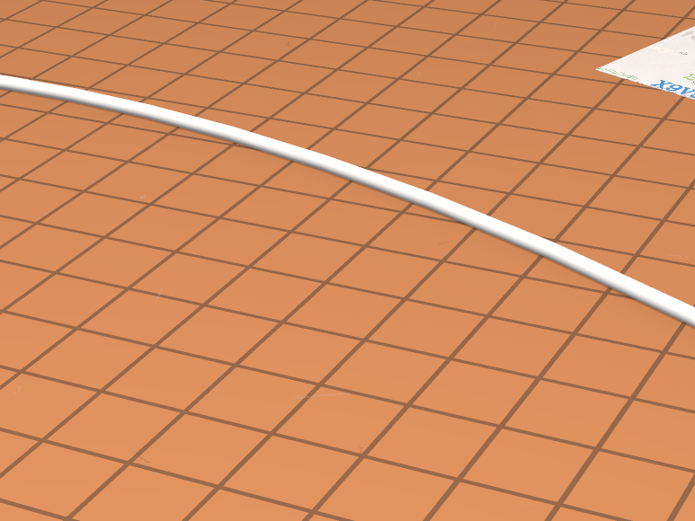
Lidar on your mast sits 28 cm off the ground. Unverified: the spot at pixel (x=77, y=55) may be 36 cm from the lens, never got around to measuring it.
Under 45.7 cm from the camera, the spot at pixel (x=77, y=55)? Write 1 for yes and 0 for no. 0
